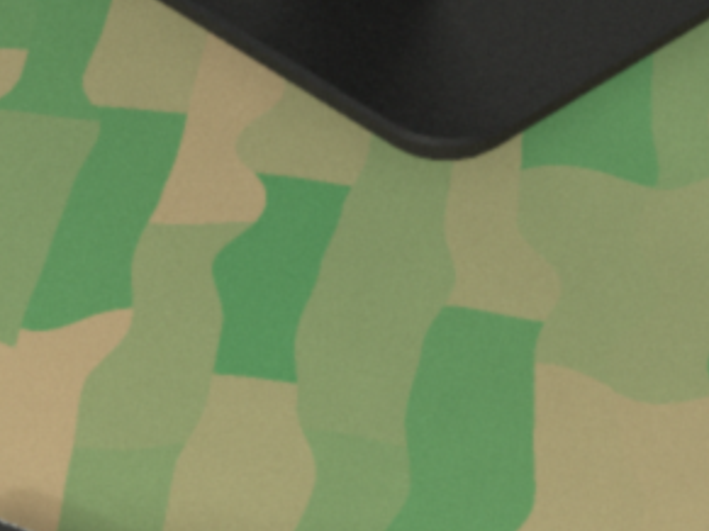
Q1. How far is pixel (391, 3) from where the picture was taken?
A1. Estimated at 97 centimetres.

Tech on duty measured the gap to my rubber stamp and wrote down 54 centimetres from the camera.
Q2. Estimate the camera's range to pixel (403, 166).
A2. The camera is 90.9 centimetres from pixel (403, 166).

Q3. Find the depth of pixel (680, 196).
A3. Roughly 89.8 centimetres from the viewpoint.

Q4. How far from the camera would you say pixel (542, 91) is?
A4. I'd say 92.8 centimetres.

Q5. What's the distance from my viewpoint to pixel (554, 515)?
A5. Close to 77.8 centimetres.

